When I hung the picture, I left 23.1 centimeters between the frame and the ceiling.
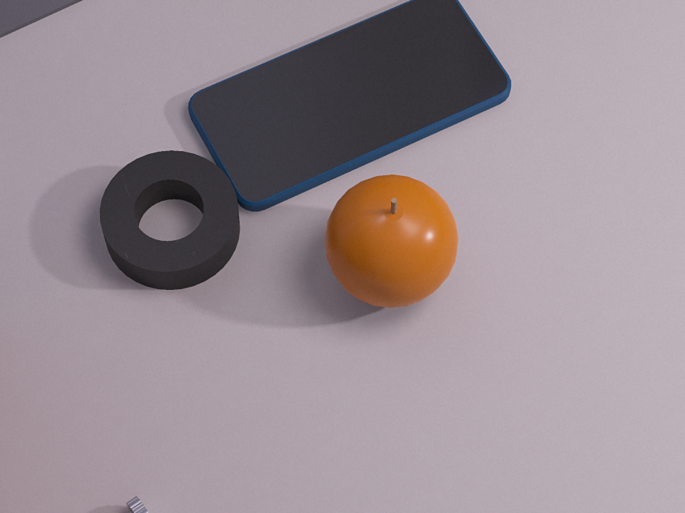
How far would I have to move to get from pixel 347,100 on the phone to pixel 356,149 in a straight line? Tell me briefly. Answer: Roughly 2.8 centimeters.
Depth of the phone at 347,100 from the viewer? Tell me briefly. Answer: 76.5 centimeters.
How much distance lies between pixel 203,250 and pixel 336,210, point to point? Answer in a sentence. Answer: That's roughly 6.5 centimeters.
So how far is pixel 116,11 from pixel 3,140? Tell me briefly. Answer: Close to 9 centimeters.
